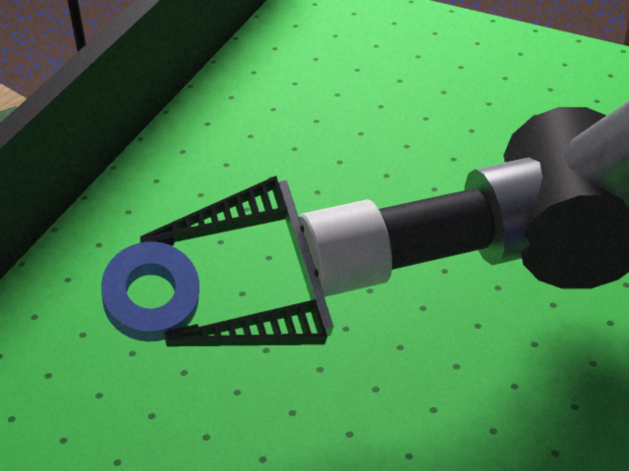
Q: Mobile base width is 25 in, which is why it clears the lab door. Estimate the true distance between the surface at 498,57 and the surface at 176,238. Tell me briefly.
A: Just about 19.5 in.
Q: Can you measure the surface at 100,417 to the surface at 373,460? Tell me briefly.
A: About 7.8 in.
